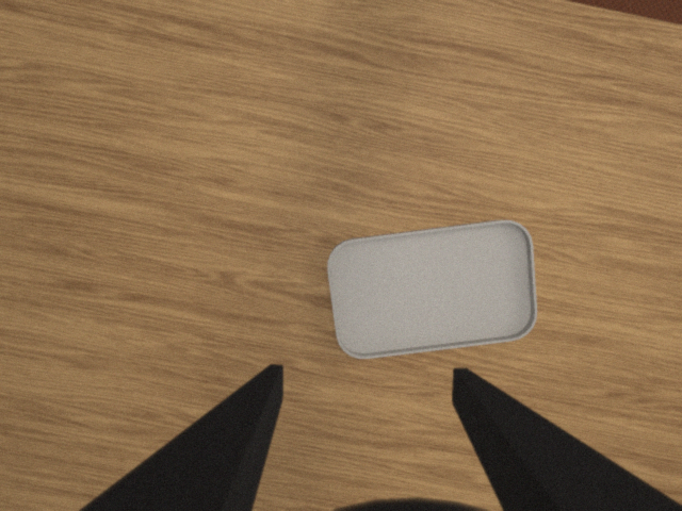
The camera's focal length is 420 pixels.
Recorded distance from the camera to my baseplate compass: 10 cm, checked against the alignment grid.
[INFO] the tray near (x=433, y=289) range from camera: 42.5 cm
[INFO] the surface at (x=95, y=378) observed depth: 44.2 cm
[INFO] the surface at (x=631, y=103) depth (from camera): 40.3 cm
